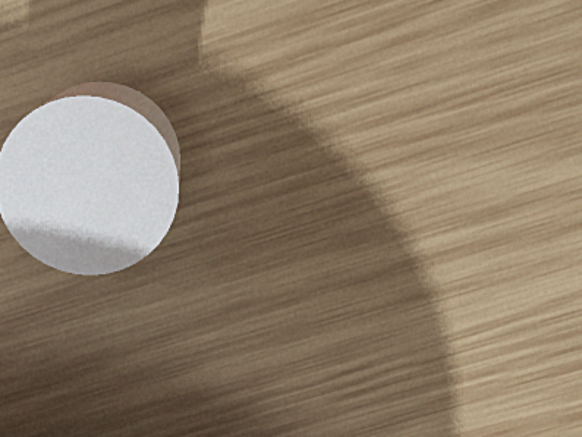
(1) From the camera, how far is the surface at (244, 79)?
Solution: That's 18cm.
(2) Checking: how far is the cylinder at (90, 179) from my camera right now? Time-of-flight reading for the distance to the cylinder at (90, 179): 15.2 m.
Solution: Roughly 15.2cm. The 15.2 m figure must have the wrong number or unit.
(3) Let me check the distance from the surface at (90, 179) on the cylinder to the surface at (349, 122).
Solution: About 6.6cm, straight-line.
